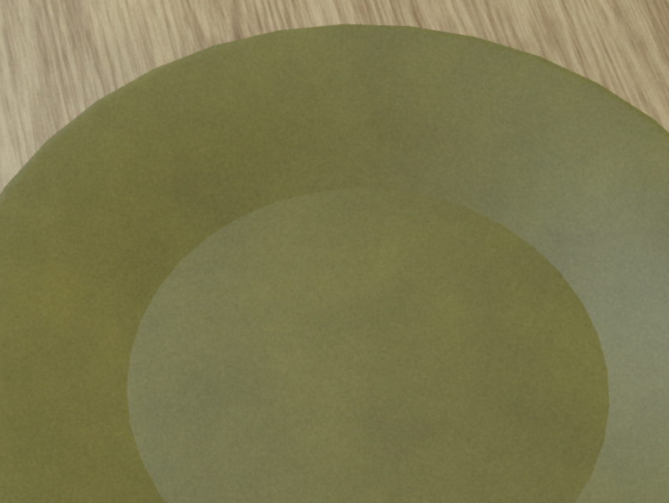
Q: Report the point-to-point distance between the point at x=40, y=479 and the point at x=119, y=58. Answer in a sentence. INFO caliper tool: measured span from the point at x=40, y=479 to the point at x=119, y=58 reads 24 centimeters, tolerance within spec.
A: The segment joining the point at x=40, y=479 and the point at x=119, y=58 has a length of 24 centimeters.
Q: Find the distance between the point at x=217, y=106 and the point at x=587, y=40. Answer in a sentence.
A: The point at x=217, y=106 and the point at x=587, y=40 are 18.7 centimeters apart.
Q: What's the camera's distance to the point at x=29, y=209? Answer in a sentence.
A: The point at x=29, y=209 has a depth from the camera of 87.7 centimeters.
